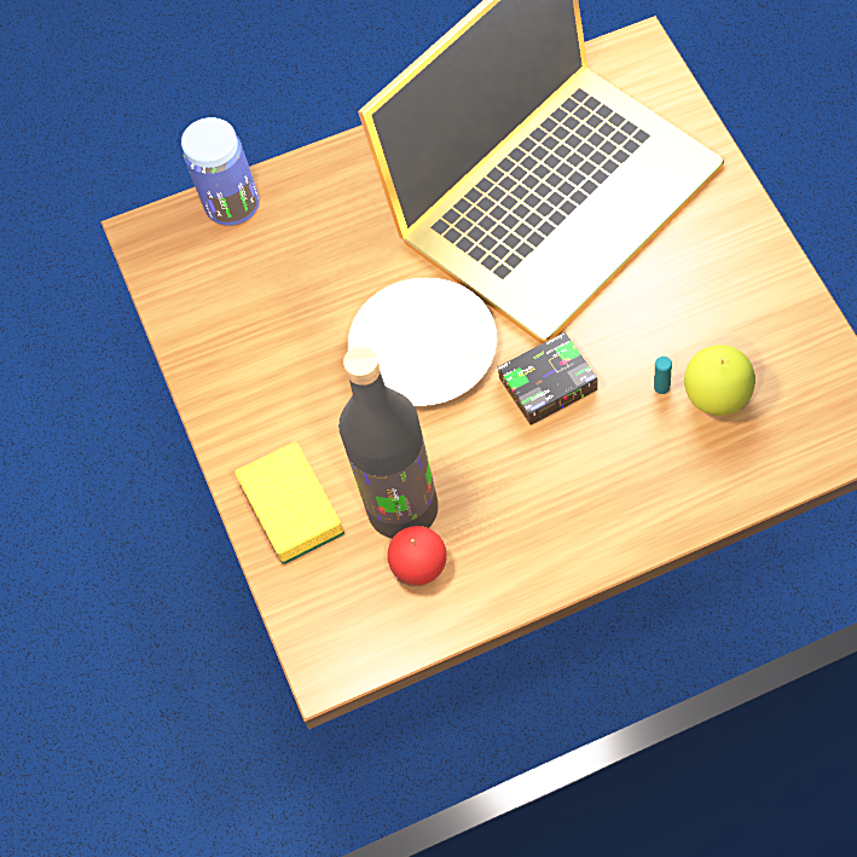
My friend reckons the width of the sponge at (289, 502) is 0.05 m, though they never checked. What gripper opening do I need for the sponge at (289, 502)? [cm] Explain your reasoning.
Distance ≈ 160.2 cm
Endpoints: (259, 518), (320, 486)
Size in the image = √((320 − 259)² + (518 − 486)²) = 69 px
Focal length ≈ 1540 px
Real size = distance × size in the image ÷ focal length = 160.2 × 69 ÷ 1540 = 7.2 cm
